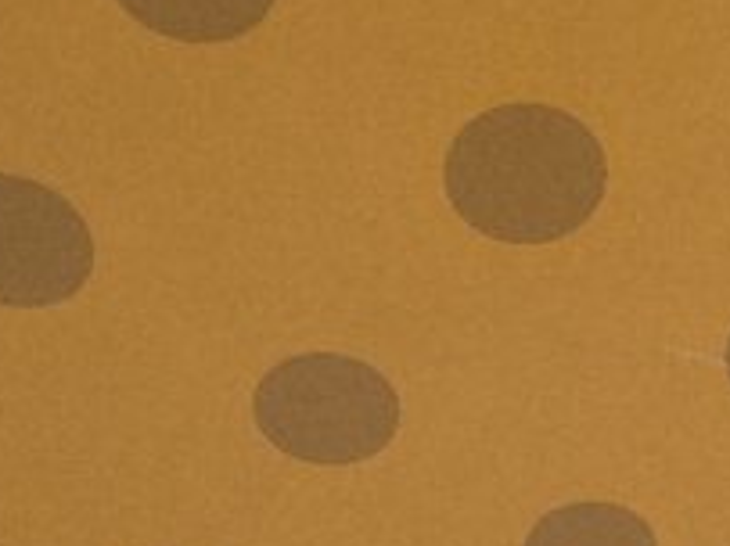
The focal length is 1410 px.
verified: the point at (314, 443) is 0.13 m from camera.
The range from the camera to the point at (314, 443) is 0.13 m.
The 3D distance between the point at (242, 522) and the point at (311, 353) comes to 0.02 m.
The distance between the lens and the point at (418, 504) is 0.13 m.
